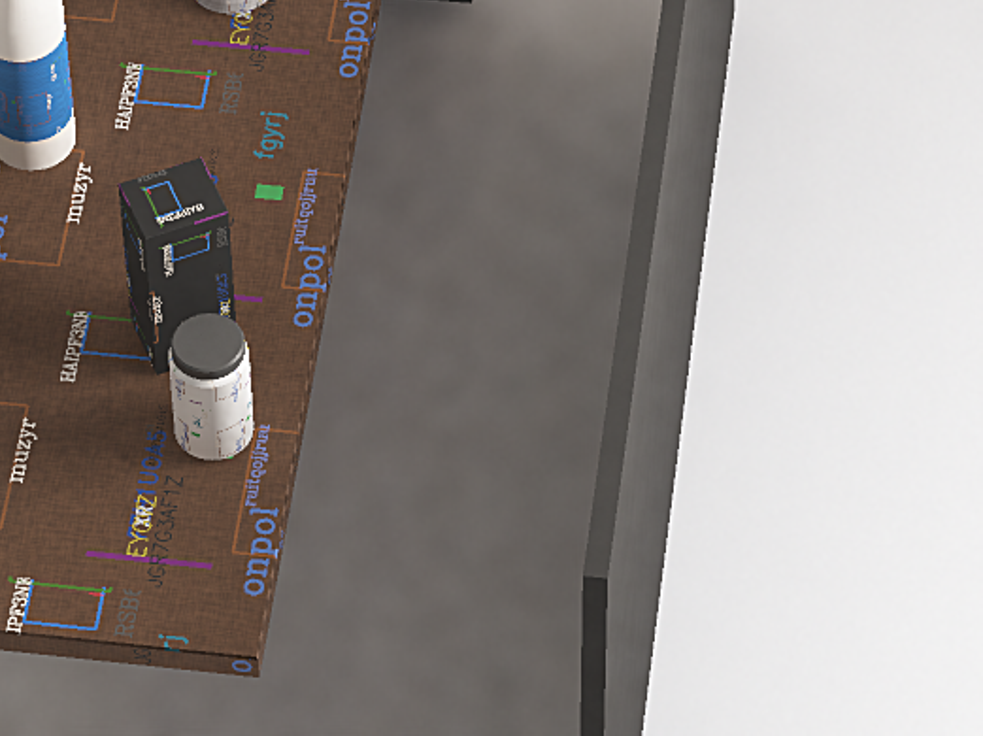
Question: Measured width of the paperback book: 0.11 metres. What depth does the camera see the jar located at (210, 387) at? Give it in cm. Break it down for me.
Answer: Actual size ≈ 6.5 cm
Opposite edges: (173, 389), (250, 383)
Size in the image = √((250 - 173)² + (389 - 383)²) = 77 px
Focal length ≈ 5360 px
Distance from the camera = focal length × actual size / size in the image = 5360 × 6.5 / 77 = 452.5 cm
